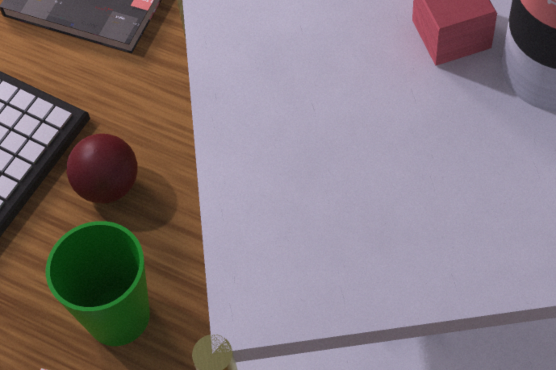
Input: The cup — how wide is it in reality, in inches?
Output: 2.6
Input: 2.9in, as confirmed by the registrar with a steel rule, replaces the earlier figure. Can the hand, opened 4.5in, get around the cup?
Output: Yes
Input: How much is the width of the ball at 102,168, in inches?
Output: 2.4
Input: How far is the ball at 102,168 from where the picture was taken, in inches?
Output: 38.8
